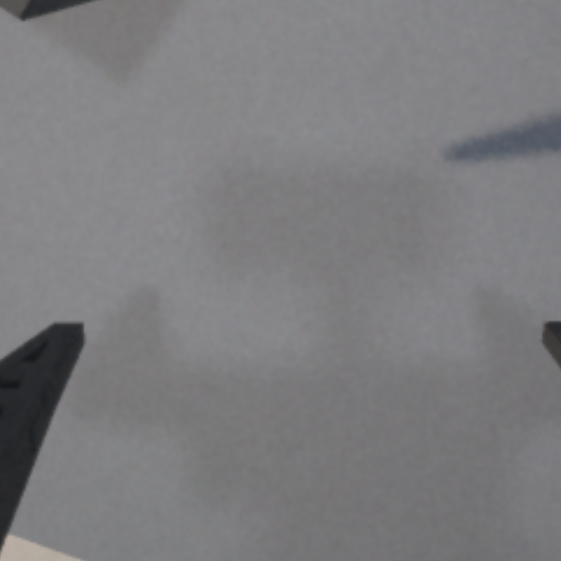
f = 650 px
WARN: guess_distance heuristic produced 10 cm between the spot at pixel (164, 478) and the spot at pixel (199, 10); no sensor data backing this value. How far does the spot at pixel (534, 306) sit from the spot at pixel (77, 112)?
~13 cm
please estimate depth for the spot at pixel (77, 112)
~15.3 cm
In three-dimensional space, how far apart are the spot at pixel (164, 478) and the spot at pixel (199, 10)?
~13.4 cm
